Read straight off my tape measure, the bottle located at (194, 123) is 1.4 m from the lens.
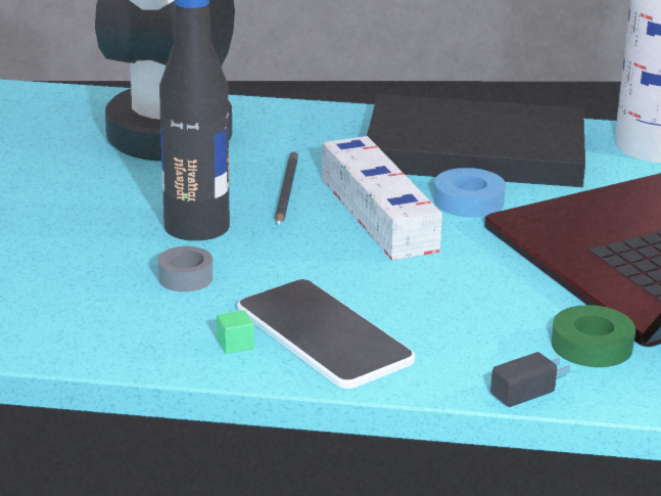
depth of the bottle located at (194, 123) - 1.4 m
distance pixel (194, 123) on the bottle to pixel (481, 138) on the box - 0.34 m
